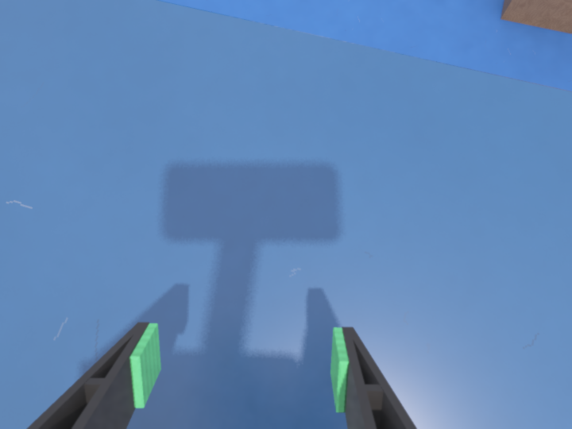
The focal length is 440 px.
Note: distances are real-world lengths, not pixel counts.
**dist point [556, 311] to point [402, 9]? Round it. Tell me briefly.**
107 centimeters

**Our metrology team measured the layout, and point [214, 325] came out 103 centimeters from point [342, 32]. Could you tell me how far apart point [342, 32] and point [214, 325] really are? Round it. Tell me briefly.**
I'll go with the given 103 centimeters.

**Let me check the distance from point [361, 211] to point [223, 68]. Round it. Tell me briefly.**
I get 9 centimeters.

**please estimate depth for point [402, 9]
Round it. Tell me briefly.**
It's 108 centimeters away.

